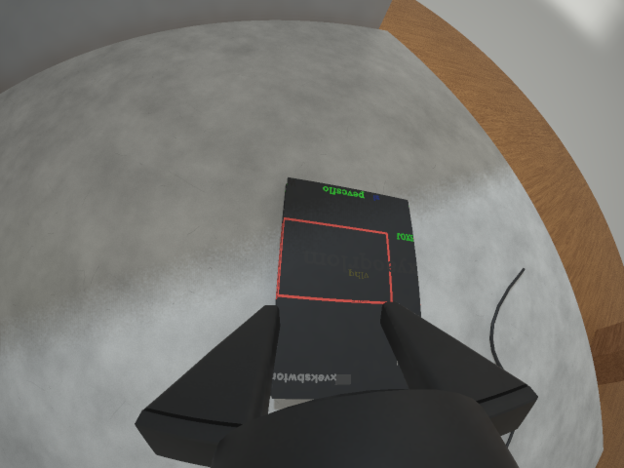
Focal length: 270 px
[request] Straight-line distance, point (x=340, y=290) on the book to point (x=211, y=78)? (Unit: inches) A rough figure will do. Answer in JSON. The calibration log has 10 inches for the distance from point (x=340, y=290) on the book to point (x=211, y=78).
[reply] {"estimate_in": 10}
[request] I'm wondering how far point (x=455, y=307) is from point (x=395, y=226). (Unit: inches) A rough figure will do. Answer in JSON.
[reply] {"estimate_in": 4}
